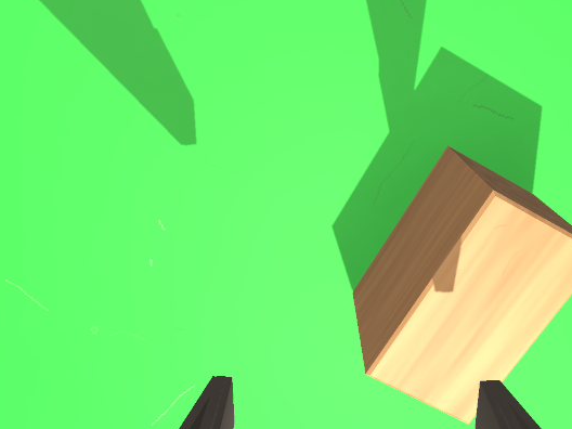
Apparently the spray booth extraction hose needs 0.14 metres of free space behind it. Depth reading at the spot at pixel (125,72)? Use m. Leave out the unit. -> 0.23
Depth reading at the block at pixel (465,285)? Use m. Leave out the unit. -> 0.187
